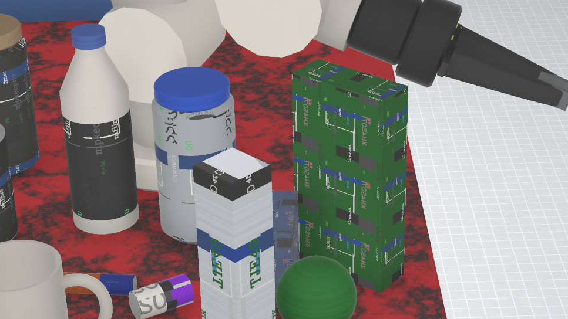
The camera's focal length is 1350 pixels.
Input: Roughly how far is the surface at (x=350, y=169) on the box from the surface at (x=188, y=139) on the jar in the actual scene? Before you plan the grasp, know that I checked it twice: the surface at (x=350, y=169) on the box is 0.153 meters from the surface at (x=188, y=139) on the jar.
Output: From what you told me, 0.153 meters.
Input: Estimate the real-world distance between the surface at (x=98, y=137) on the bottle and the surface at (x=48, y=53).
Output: Straight line: 0.451 meters.
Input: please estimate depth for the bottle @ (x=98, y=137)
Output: Depth: 1.218 meters.
